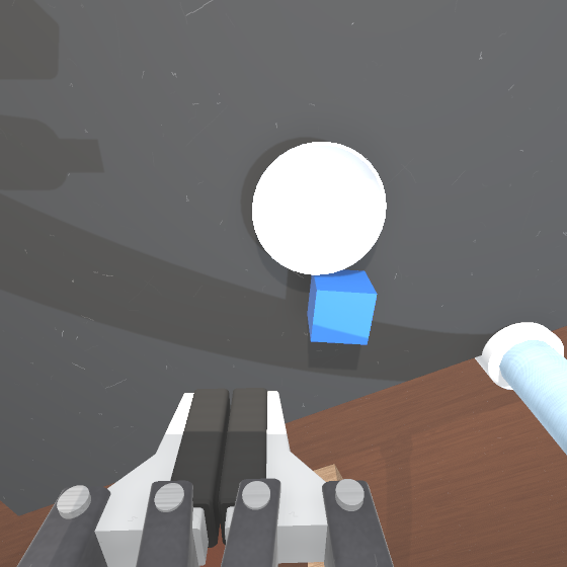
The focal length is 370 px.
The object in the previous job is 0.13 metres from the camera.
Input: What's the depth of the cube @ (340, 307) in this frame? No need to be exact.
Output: 0.37 metres
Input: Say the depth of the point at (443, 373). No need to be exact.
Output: 1.55 metres
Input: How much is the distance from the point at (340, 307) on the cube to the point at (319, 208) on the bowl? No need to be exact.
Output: 0.11 metres
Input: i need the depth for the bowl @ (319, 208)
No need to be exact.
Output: 0.38 metres
